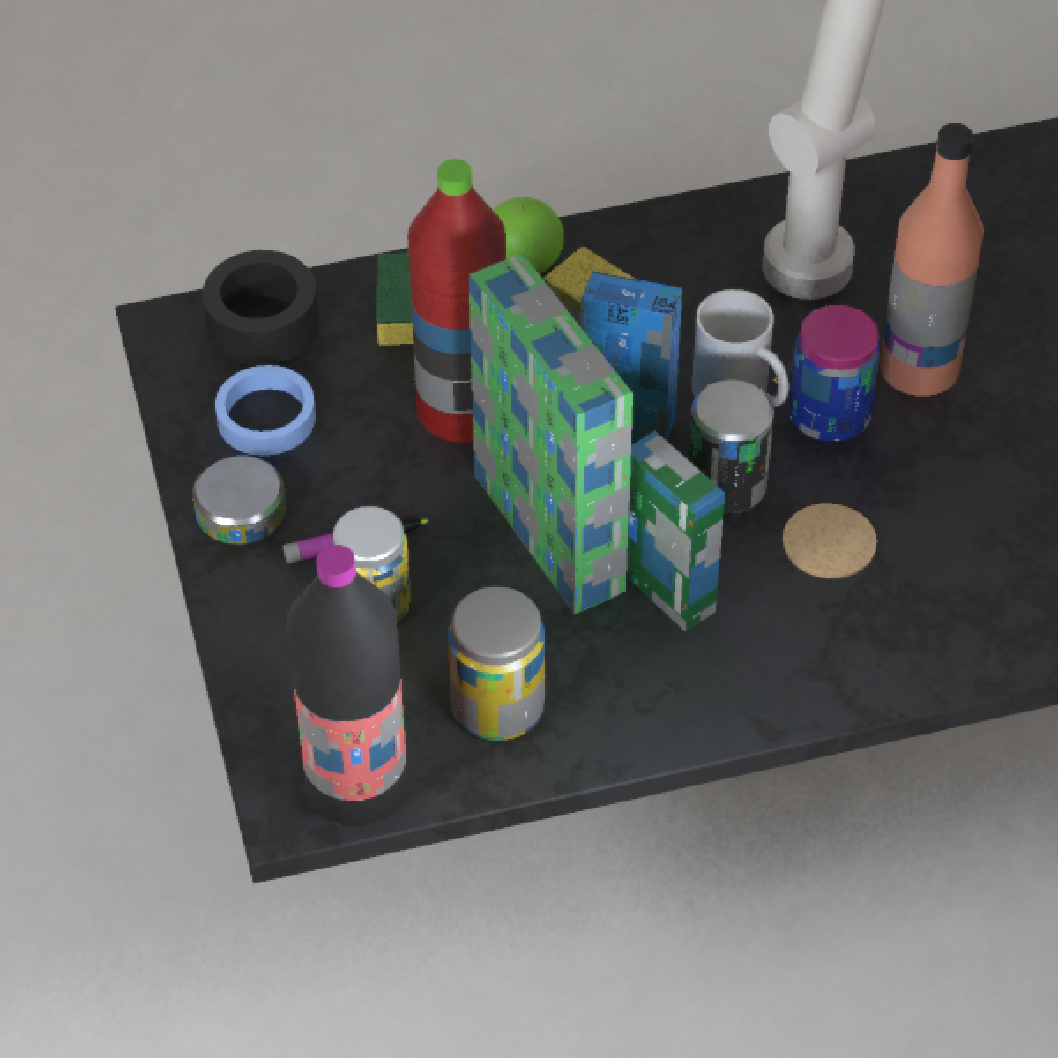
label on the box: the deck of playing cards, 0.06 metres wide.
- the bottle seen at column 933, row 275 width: 0.07 metres.
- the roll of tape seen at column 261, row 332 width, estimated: 0.11 metres.
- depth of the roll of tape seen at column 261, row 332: 2.68 metres.
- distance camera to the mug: 2.57 metres.
